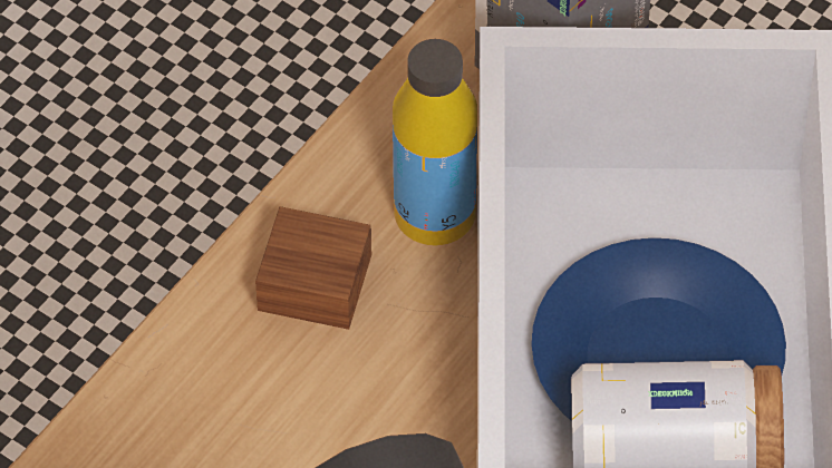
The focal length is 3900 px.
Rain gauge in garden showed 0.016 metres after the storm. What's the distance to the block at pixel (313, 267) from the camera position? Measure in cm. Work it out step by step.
Actual size ≈ 5.7 cm
Opposite edges: (264, 257), (364, 278)
Apparent size = sqrt((364 - 264)^2 + (278 - 257)^2) = 102 px
Depth = focal length * actual size / apparent size = 3900 * 5.7 / 102 = 217.9 cm
